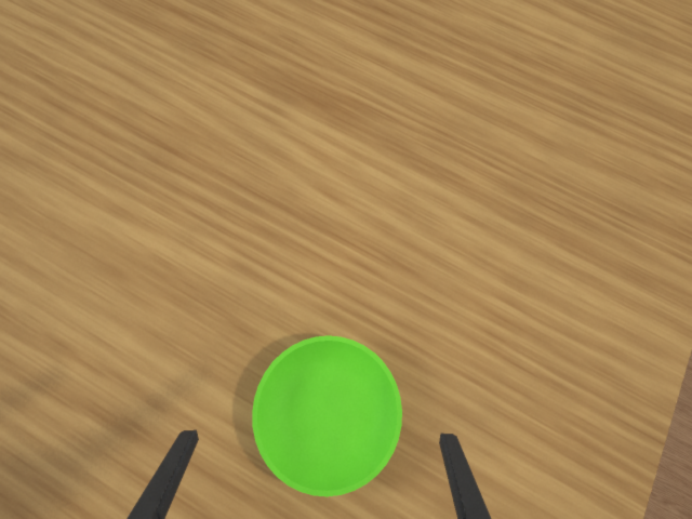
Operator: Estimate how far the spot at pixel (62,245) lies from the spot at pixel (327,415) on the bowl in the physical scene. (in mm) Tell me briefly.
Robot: 220 millimetres or so.
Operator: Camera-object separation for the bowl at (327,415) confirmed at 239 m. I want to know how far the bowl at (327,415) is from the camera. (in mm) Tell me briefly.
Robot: About 239 millimetres, going by the photo. Is 239 m a typo?
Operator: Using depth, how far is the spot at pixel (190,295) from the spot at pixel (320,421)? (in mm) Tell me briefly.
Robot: 122 millimetres
